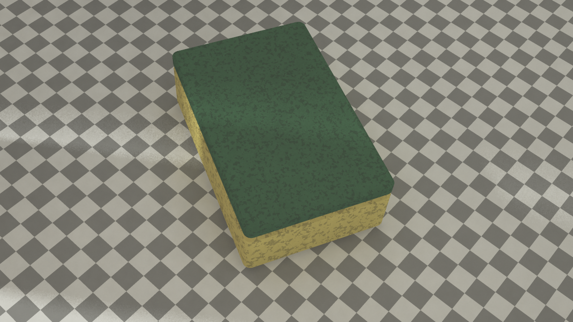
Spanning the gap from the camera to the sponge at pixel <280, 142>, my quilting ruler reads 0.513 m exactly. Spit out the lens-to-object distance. 0.513 m
